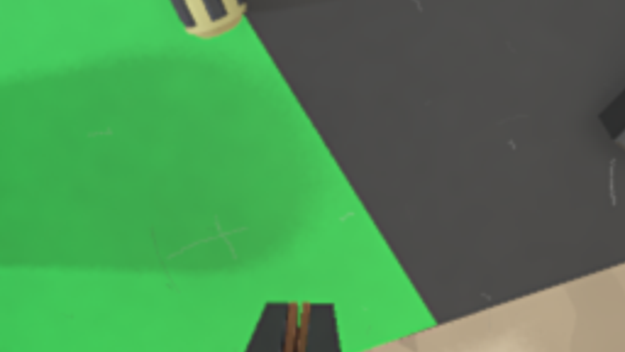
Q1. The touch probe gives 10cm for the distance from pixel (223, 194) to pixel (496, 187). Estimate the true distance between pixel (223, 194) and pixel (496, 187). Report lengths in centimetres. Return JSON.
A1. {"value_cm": 10}

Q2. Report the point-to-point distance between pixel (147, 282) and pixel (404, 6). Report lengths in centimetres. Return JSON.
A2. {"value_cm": 14.8}

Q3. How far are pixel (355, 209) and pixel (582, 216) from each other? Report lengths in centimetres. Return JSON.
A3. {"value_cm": 8.6}

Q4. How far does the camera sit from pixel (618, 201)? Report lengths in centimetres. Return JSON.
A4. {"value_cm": 25.4}

